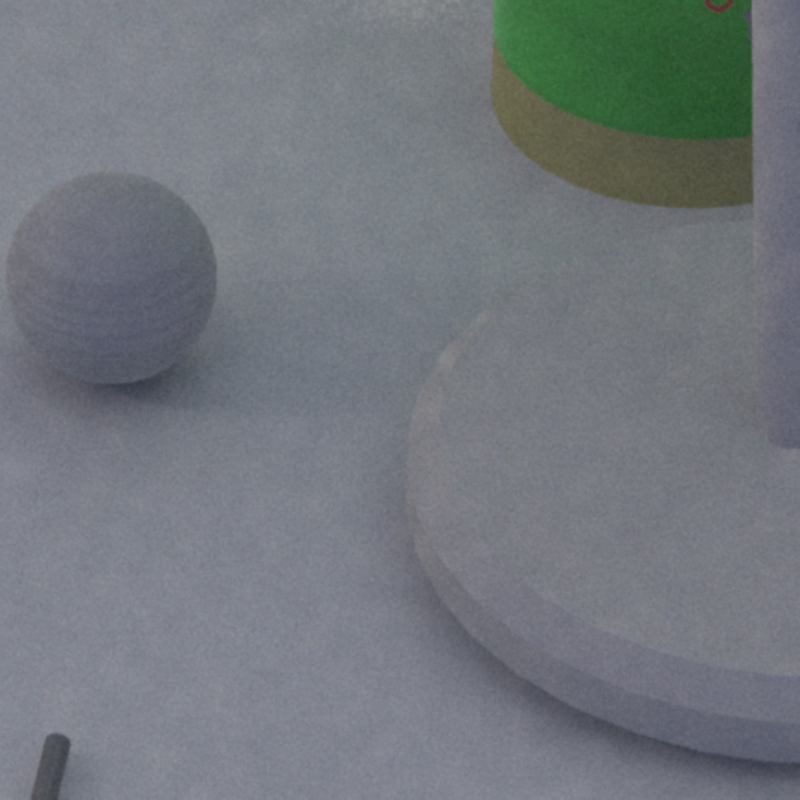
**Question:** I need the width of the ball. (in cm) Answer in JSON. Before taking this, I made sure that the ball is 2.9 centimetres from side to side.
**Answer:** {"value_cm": 2.9}

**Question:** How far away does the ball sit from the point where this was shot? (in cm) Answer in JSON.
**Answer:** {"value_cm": 67.4}

